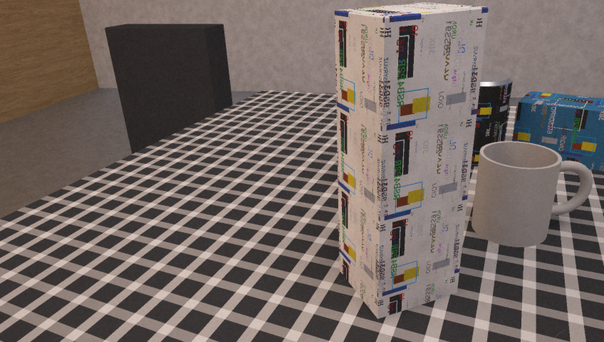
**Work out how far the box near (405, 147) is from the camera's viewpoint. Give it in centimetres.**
roughly 29.1 centimetres

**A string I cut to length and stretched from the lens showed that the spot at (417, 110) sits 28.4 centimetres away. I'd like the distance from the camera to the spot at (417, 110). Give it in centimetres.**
28.4 centimetres

